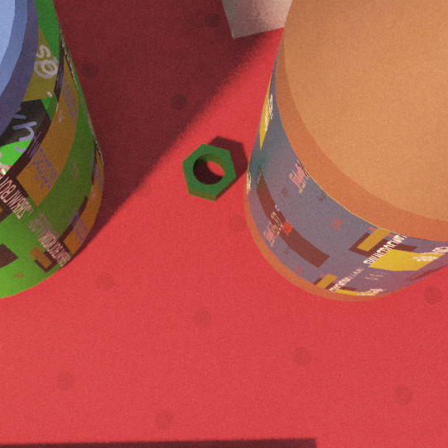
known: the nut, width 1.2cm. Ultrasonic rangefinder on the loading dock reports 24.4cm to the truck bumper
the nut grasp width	1.2cm
